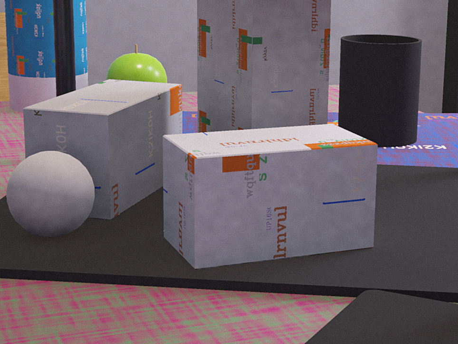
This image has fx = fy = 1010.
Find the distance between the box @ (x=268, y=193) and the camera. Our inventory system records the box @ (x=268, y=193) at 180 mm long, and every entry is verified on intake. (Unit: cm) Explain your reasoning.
Actual span = 18.0 cm (given)
Edge pixels: (164, 203), (375, 189)
Span in pixels = √((375 − 164)² + (203 − 189)²) = 211 px
Depth = focal length × actual span ÷ span in pixels = 1010 × 18.0 ÷ 211 = 86.2 cm
